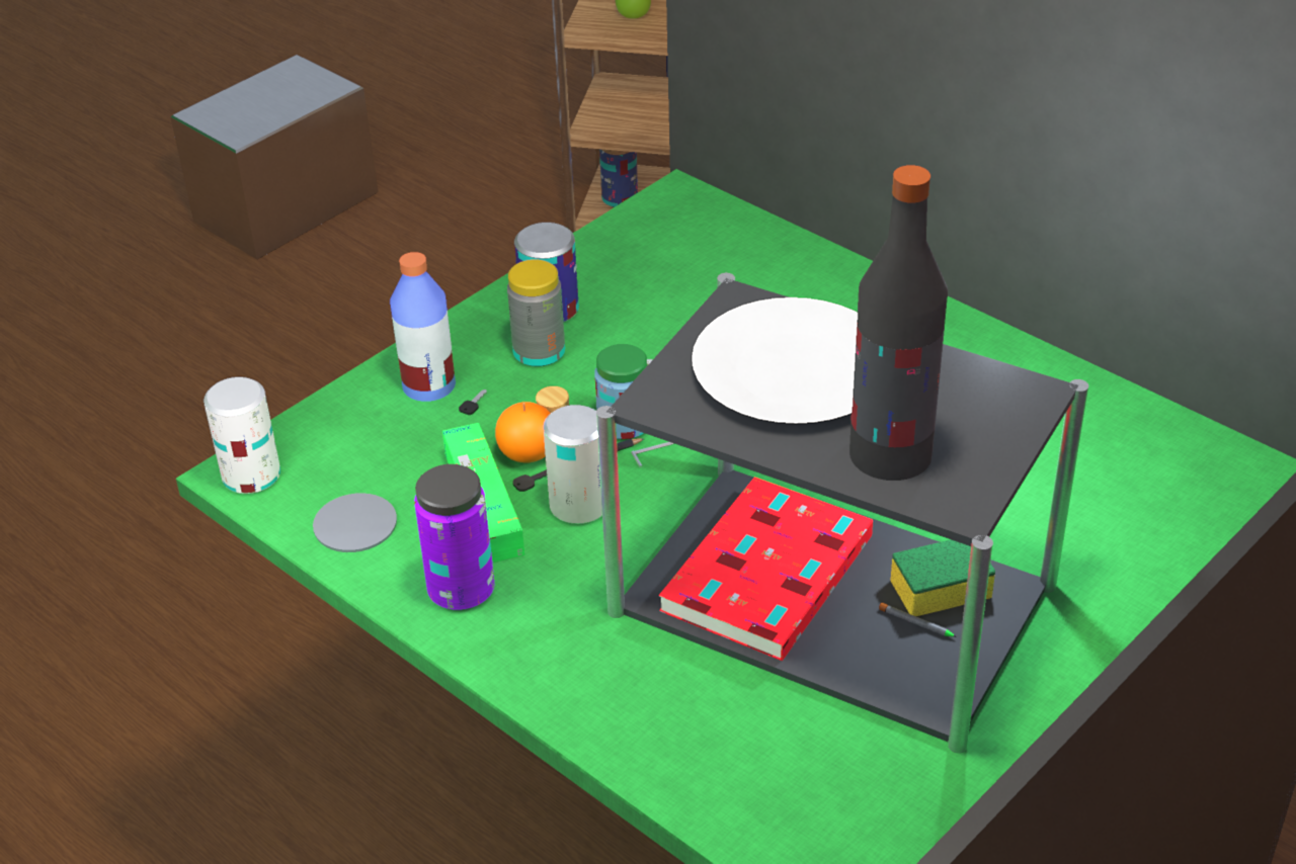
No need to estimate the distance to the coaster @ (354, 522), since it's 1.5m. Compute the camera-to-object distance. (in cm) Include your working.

Distance from the camera ≈ 150.0 cm (given)
Answer: 150.0 cm
